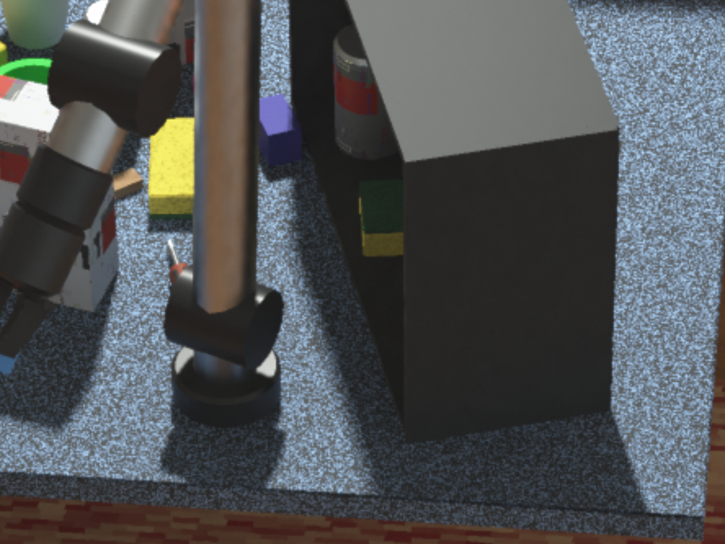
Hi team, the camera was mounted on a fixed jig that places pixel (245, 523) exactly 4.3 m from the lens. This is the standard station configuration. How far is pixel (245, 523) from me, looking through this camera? 4.3 m.
